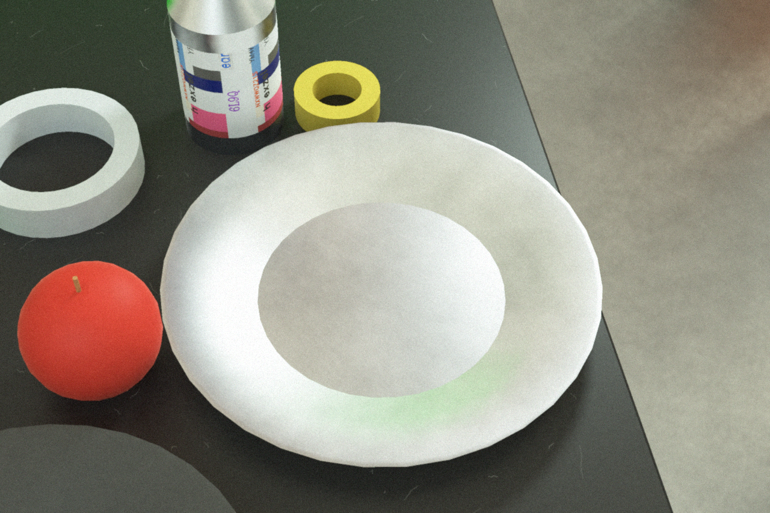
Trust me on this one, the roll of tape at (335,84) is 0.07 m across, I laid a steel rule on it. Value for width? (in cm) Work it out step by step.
True size = 7.0 cm (from the question)
So the width is 7.0 cm.
